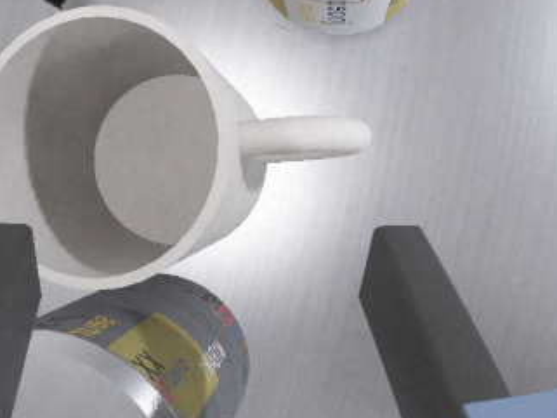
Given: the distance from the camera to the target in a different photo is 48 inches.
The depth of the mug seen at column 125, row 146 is 9 inches.
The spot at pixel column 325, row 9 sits 8 inches from the camera.
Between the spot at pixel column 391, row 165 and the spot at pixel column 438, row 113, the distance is 1 inch.
